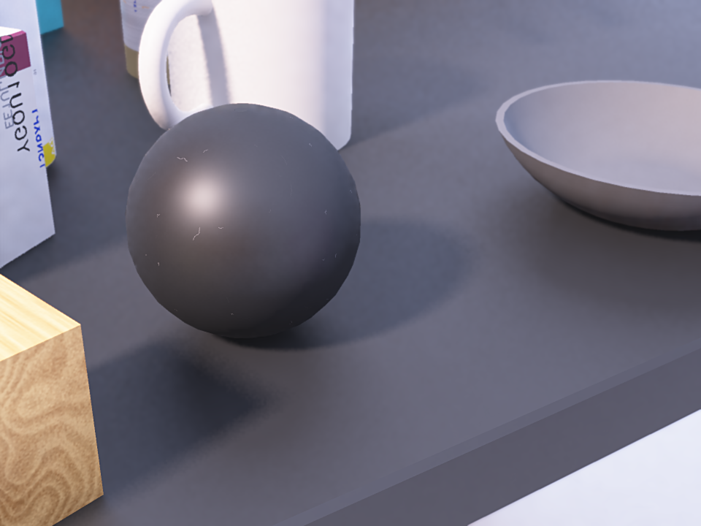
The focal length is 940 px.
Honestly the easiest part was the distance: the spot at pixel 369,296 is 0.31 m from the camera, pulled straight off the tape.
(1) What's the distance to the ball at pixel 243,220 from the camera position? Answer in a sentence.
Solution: Measured from the camera, the ball at pixel 243,220 is 0.245 m away.
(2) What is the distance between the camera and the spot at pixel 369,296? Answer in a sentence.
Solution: The camera sees the spot at pixel 369,296 at a depth of 0.31 m.
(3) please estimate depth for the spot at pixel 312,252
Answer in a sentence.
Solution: Measured from the camera, the spot at pixel 312,252 is 0.254 m away.
